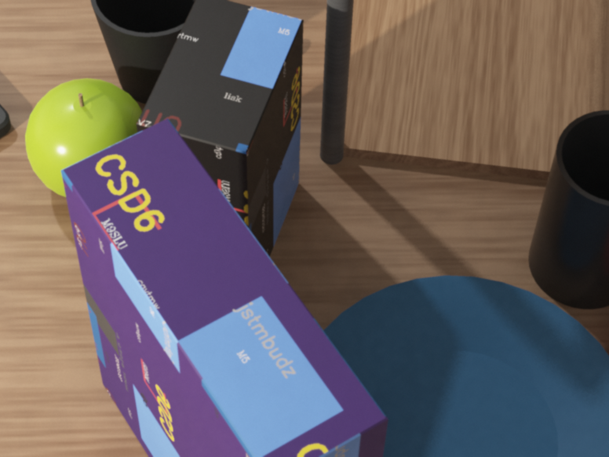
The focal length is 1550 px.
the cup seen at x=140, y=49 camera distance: 0.938 meters
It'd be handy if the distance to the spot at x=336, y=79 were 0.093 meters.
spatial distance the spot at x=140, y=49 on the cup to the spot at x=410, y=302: 0.224 meters
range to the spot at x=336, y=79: 0.904 meters
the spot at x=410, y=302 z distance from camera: 0.904 meters
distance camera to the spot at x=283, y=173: 0.906 meters
